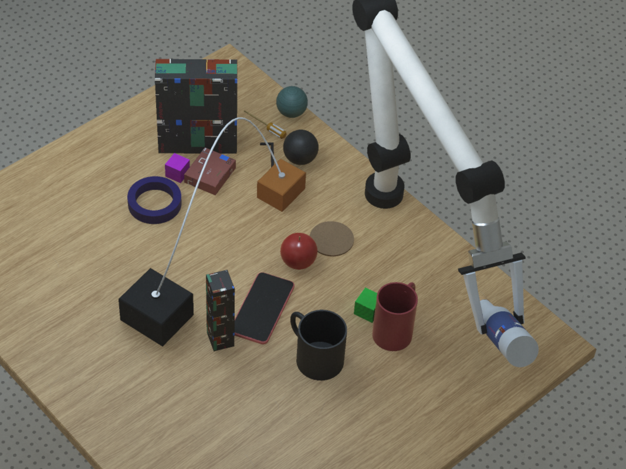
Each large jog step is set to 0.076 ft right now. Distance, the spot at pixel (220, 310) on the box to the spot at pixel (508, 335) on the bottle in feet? approximately 1.7 ft
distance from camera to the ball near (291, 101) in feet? approximately 10.4 ft
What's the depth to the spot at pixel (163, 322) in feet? approximately 9.1 ft
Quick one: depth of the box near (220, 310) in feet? approximately 9 ft
